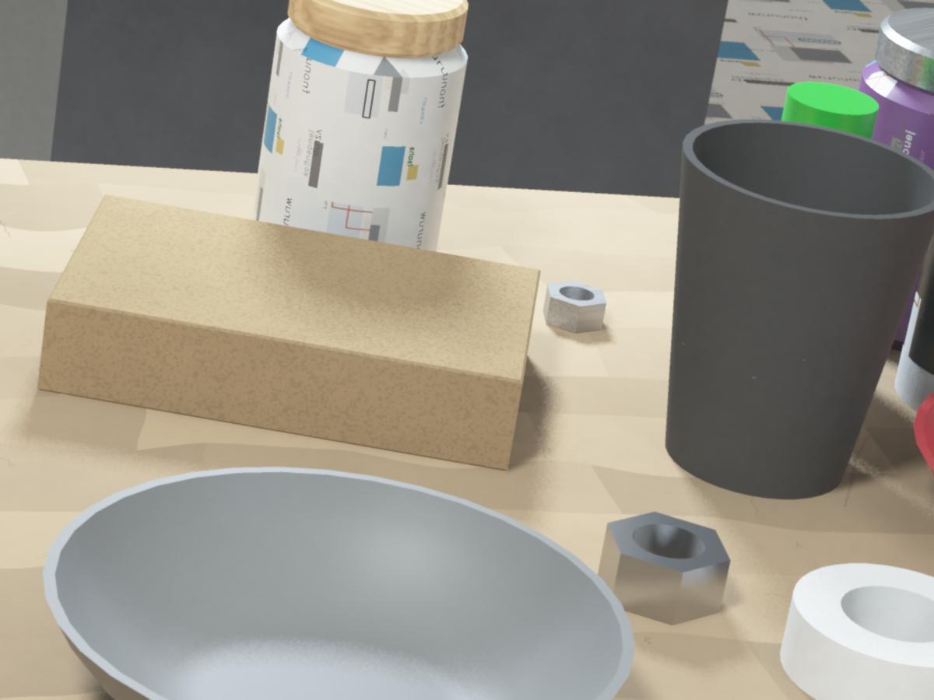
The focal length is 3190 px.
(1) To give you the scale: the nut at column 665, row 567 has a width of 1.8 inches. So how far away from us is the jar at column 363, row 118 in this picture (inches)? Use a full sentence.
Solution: The camera depth at the jar at column 363, row 118 is 51.7 inches.
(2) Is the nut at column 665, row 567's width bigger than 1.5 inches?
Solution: yes
